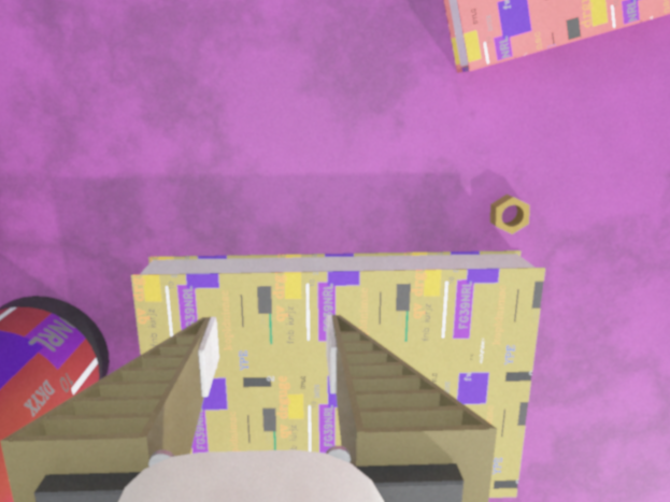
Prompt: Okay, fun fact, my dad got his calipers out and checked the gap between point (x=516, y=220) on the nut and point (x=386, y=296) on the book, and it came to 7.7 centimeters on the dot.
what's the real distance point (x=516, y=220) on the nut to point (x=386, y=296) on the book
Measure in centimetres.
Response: 7.7 centimeters

